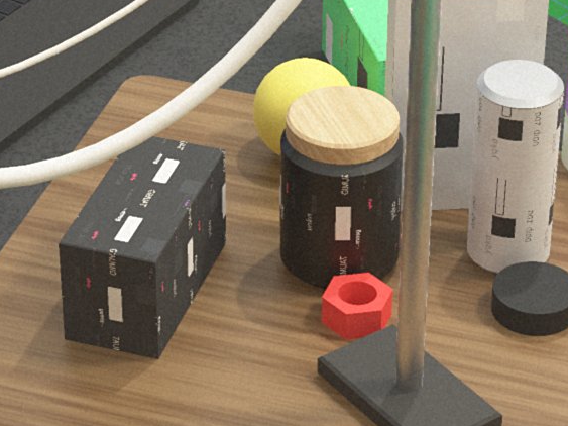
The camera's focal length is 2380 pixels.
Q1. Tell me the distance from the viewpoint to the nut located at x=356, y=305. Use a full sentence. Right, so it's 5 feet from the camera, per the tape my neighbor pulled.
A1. The distance from the camera to the nut located at x=356, y=305 is 5 feet.

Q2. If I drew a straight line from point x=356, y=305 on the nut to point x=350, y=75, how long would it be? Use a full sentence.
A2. The 3D distance between point x=356, y=305 on the nut and point x=350, y=75 comes to 1 foot.

